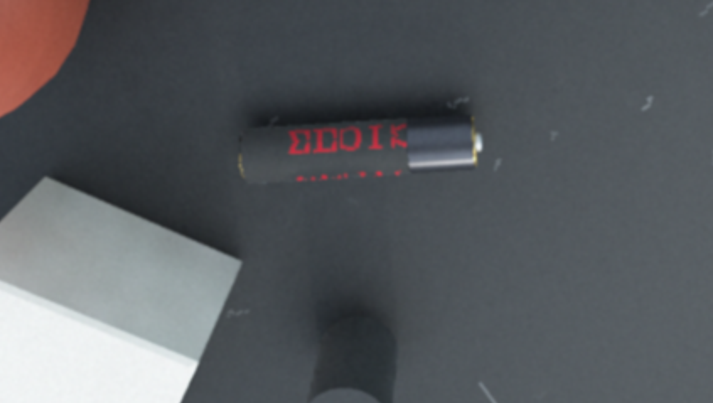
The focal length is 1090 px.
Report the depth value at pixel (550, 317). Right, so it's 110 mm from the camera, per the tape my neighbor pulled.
110 mm
